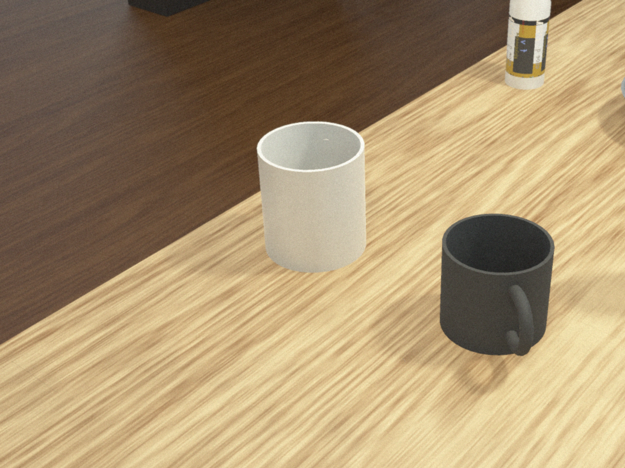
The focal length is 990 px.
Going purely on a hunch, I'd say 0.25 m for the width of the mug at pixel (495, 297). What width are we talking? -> around 0.083 m
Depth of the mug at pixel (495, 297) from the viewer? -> around 0.739 m
